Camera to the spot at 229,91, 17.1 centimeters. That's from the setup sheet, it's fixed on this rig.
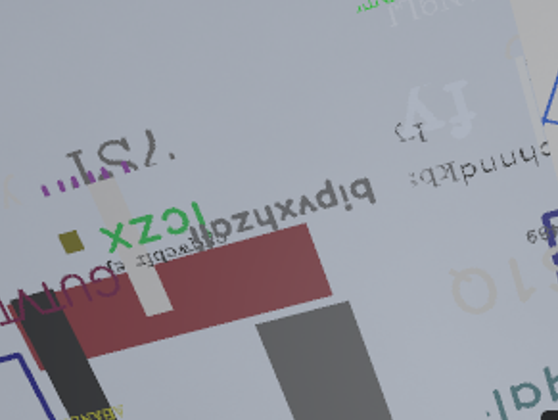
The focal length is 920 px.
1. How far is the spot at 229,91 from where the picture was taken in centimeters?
17.1
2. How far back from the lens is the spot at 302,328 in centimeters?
19.4
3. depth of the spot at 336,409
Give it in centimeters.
20.3
